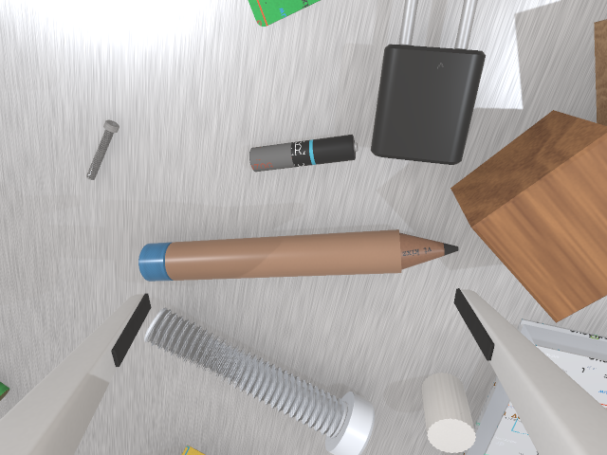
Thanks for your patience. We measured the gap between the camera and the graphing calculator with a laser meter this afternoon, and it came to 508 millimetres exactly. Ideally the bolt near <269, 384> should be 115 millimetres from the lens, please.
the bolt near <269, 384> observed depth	205 millimetres
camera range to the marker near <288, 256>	178 millimetres
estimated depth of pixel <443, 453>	228 millimetres
